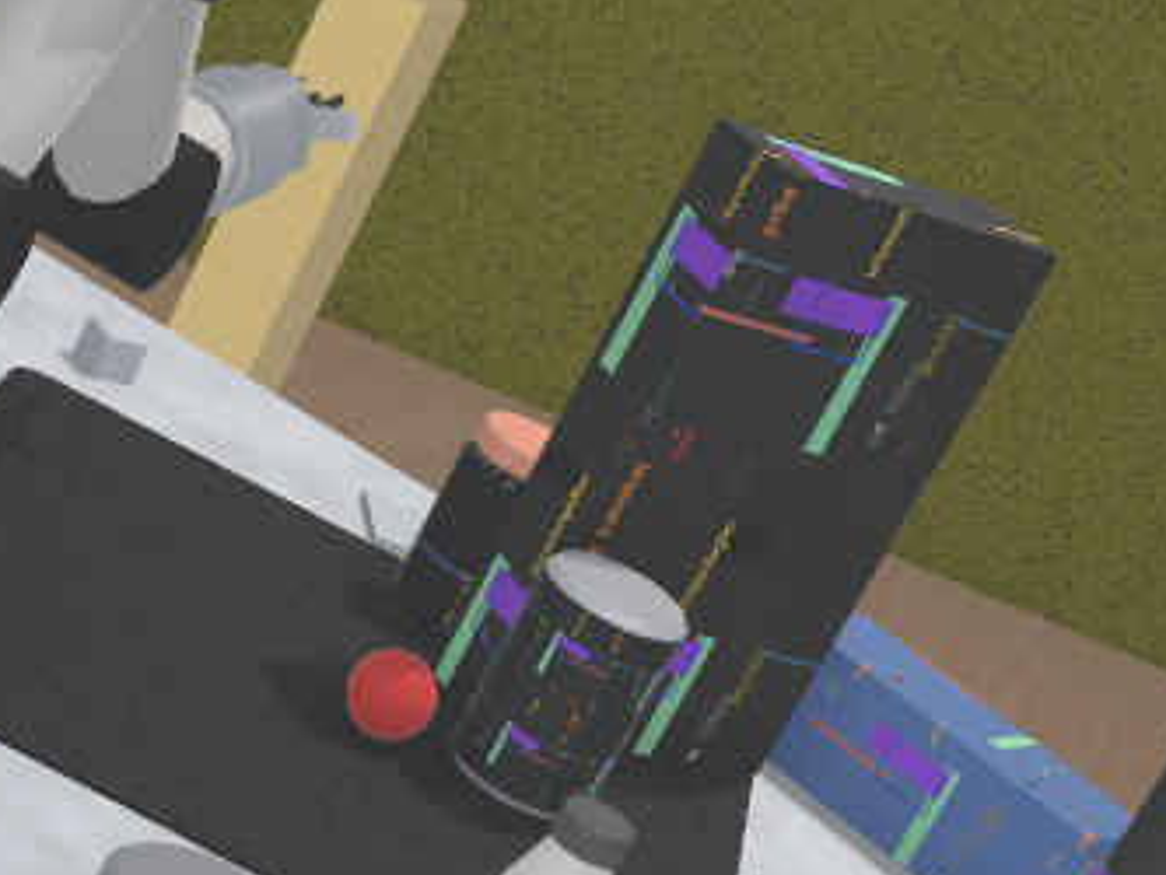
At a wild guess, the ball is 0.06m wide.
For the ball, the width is 0.04m.
